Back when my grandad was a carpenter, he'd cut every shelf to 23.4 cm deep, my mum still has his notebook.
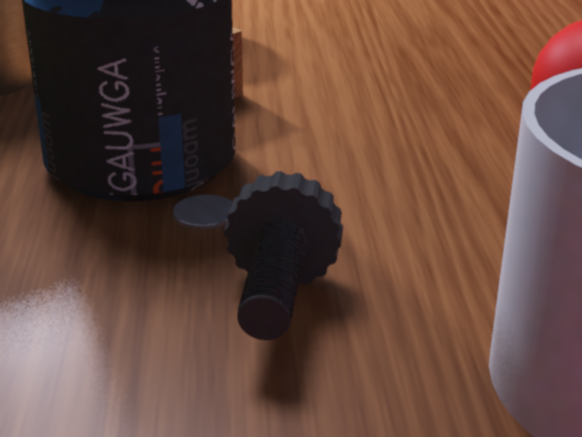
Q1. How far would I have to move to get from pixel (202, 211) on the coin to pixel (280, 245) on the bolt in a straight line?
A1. 7.7 cm

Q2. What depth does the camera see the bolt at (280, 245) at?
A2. 29.7 cm

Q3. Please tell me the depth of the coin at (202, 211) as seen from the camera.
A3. 36.6 cm

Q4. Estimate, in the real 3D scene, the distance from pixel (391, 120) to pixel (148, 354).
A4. 19.9 cm

